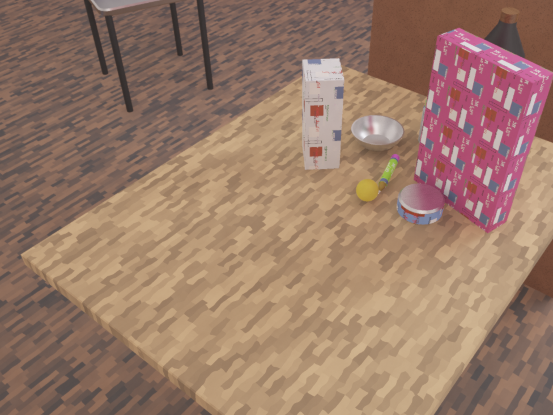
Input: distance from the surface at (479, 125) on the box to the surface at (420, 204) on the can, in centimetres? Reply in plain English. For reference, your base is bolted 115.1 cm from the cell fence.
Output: About 17.7 cm.
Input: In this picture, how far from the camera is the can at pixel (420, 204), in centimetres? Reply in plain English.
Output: Looks like 105.2 cm.
